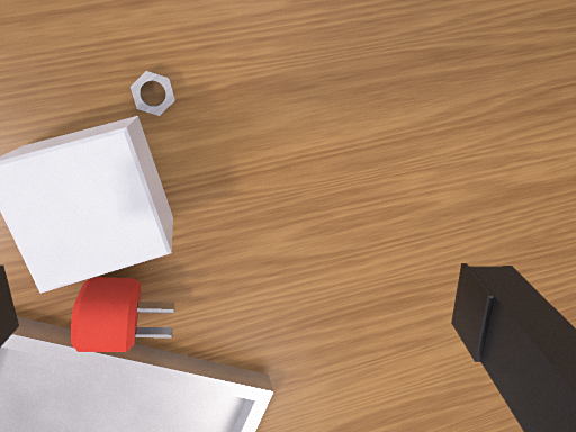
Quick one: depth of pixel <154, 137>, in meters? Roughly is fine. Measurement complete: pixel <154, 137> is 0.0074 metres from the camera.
0.0074 metres can't be right. It looks like about 0.2 metres.
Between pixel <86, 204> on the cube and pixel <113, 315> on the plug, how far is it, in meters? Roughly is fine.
0.05 metres
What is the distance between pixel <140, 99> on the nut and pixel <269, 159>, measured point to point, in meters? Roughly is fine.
0.06 metres
